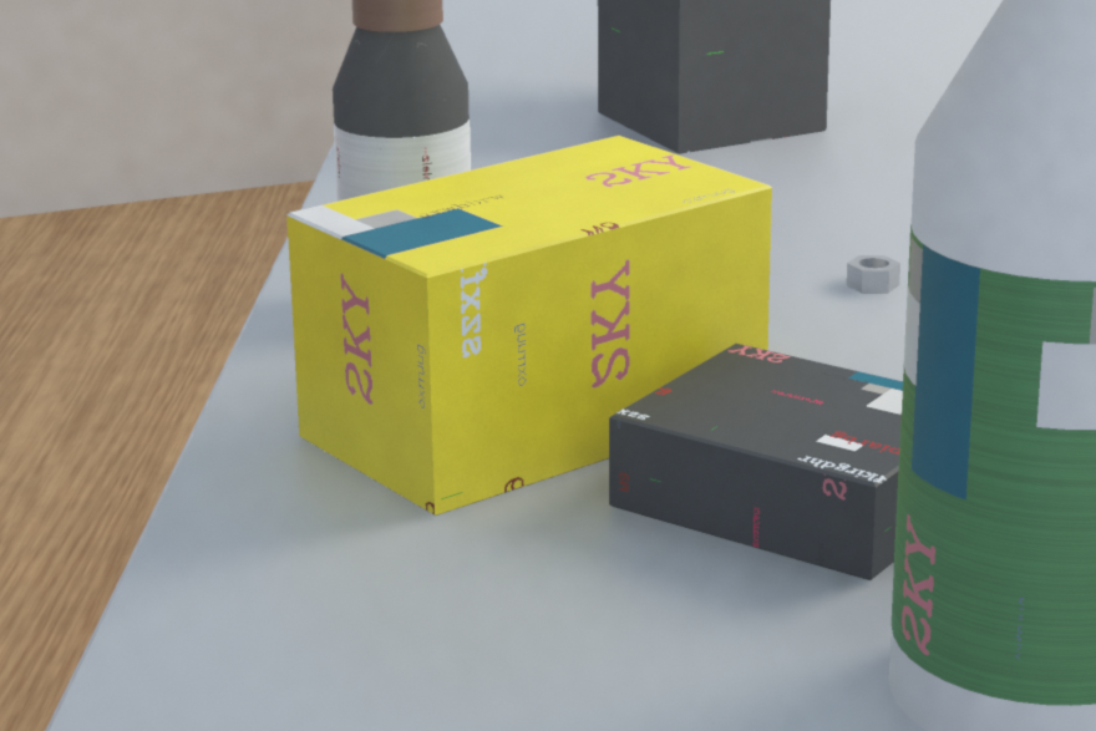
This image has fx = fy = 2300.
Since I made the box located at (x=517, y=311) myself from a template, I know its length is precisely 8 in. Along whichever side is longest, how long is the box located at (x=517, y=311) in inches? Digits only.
8
